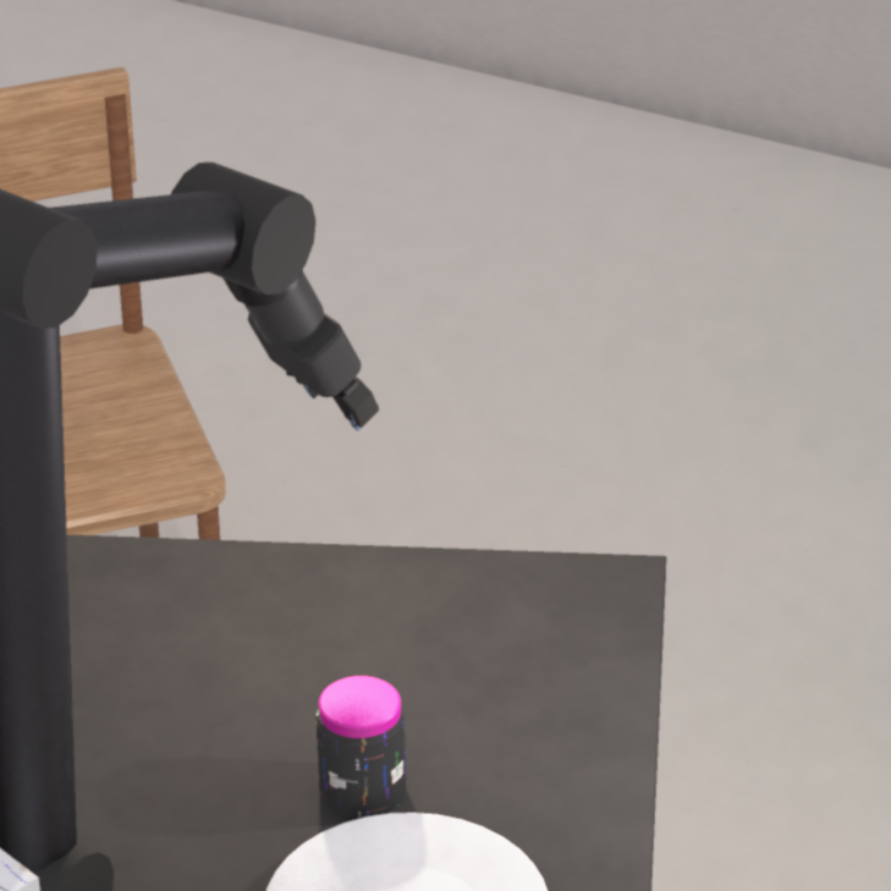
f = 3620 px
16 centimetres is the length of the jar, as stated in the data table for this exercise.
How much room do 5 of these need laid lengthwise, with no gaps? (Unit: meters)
0.8 m
